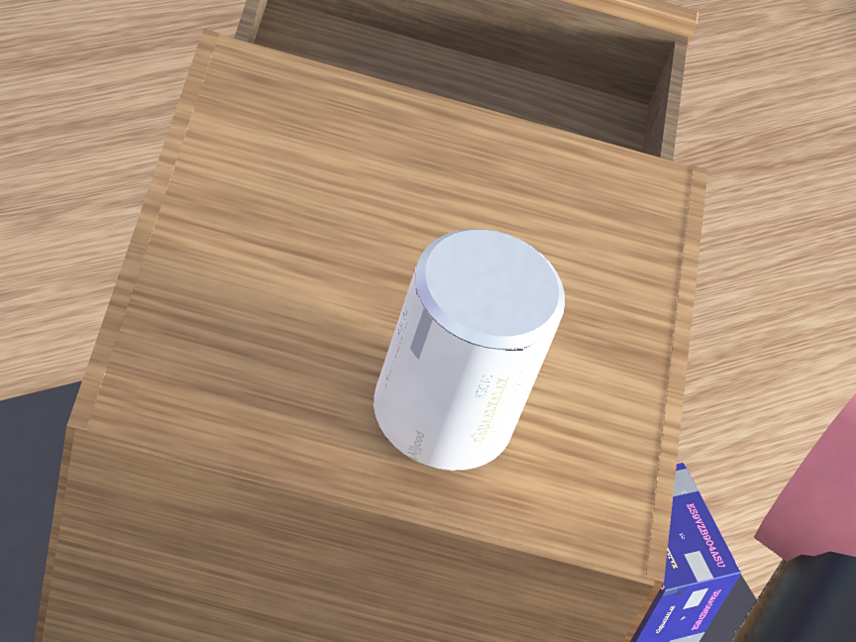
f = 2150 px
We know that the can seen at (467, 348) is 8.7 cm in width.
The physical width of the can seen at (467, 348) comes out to 8.7 cm.
